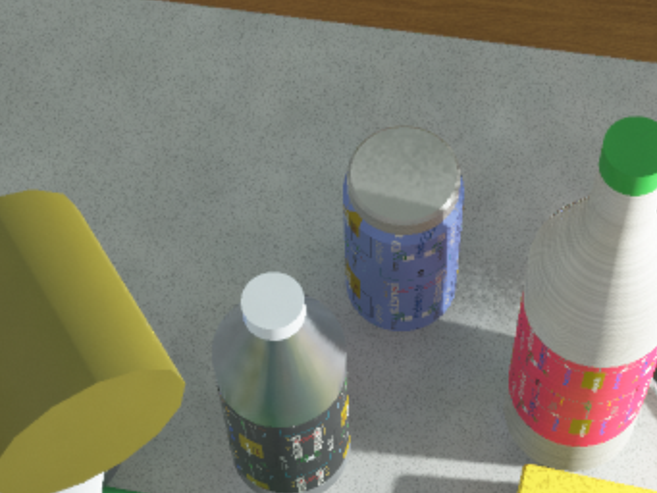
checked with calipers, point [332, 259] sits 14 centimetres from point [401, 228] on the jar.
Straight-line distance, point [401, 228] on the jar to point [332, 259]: 14 centimetres.
